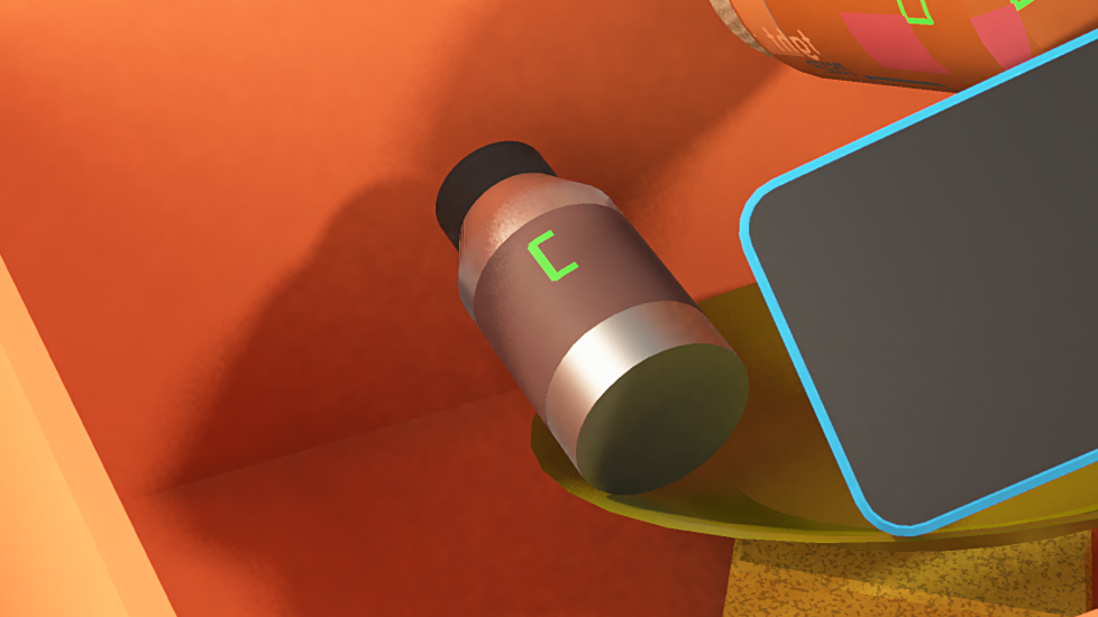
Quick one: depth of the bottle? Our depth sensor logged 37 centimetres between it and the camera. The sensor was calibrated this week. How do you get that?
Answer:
Depth ≈ 37.0 cm, as given
Answer: 37.0 cm
